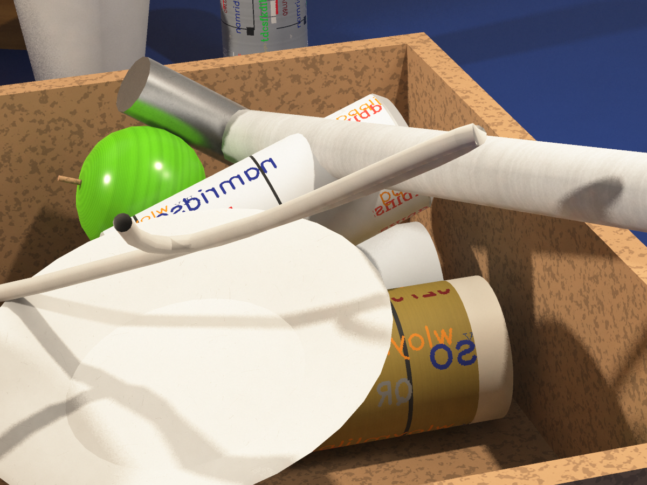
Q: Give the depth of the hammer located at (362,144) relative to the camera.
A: 753 mm, roughly.
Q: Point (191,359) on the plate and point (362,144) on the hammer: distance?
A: ~106 mm
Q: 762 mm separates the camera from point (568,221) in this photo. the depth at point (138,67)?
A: That's 855 mm.
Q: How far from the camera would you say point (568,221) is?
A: It's 762 mm away.
